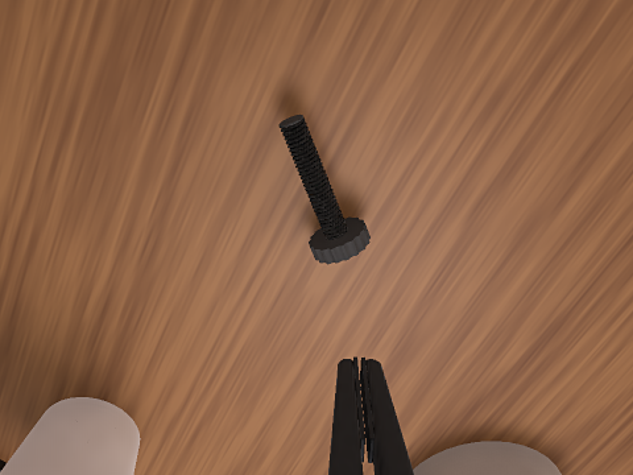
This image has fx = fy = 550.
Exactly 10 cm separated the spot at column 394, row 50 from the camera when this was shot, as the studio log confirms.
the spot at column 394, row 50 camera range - 10 cm
